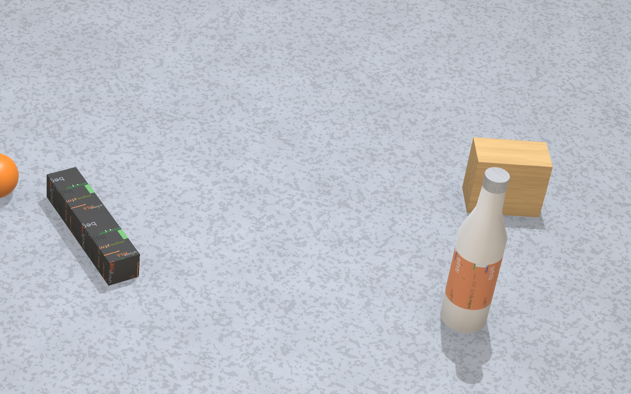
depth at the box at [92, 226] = 6.2 feet
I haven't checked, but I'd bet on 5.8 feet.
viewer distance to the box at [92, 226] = 6.2 feet
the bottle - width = 0.2 feet
